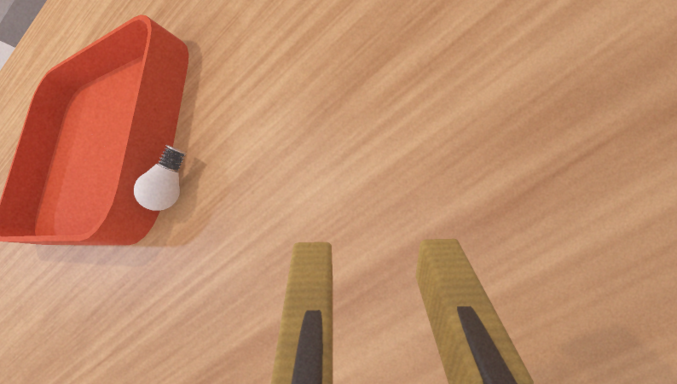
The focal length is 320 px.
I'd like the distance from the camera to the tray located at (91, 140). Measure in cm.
30.4 centimeters
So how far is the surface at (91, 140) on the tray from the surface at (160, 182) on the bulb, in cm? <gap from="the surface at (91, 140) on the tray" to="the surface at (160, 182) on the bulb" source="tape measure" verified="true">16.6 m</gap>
Roughly 16.6 centimeters. The 16.6 m figure must have the wrong number or unit.
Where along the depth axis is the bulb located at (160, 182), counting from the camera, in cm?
20.1 centimeters
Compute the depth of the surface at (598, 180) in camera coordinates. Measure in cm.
10.7 centimeters
